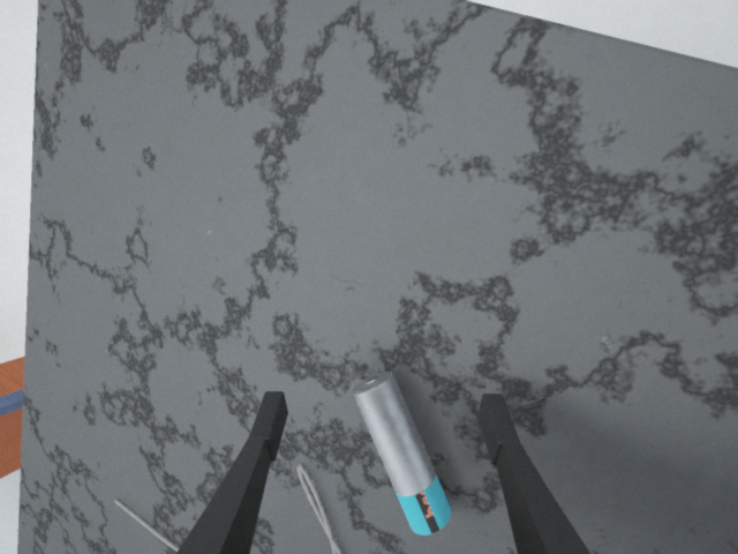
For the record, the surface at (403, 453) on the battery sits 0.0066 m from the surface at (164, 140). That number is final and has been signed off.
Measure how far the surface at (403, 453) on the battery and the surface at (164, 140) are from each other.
Roughly 0.215 m. The 0.0066 m figure must have the wrong number or unit.

